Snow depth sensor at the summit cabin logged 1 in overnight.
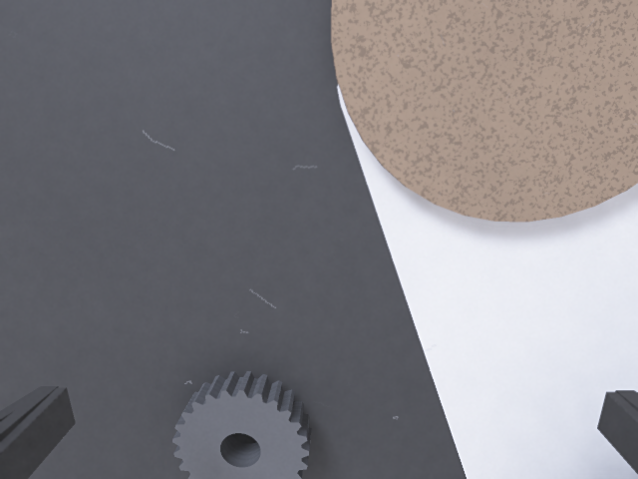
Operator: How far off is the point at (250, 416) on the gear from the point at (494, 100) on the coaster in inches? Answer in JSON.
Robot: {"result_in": 3.9}
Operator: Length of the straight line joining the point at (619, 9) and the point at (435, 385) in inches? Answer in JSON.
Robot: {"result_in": 3.9}
